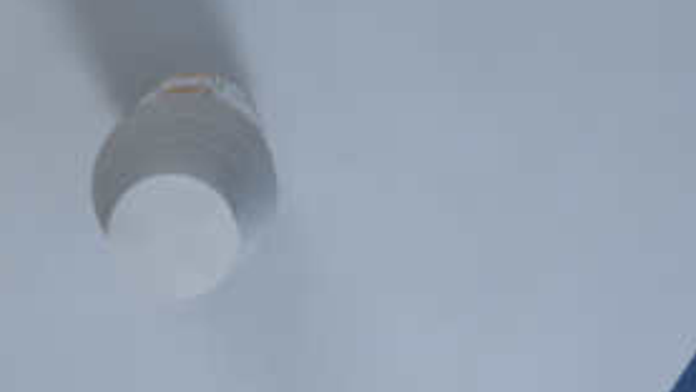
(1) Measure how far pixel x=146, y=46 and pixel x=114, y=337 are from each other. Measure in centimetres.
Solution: 13 centimetres
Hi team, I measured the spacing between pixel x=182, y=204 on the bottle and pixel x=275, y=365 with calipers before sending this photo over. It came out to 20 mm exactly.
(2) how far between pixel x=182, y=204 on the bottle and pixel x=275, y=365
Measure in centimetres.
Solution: It looks closer to 19.9 centimetres, so I'd double-check that 20 mm.
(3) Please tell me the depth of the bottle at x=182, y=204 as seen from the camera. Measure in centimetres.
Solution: 17.7 centimetres
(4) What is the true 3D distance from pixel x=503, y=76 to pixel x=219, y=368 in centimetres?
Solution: 18 centimetres
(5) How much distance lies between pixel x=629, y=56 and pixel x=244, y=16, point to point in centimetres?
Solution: 16.2 centimetres
